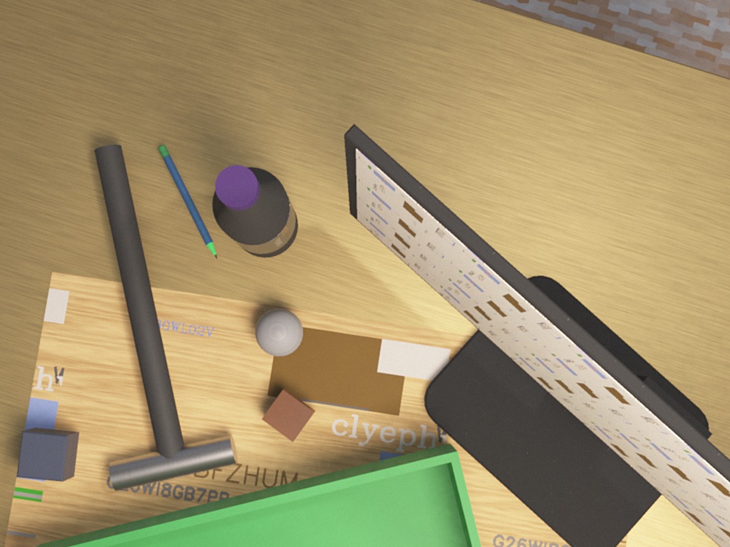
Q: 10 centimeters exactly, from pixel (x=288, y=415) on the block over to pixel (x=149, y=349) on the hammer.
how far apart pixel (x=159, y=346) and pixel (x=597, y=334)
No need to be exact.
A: About 29 centimeters.
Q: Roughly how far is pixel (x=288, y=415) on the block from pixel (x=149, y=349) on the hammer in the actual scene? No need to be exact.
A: 10 centimeters.
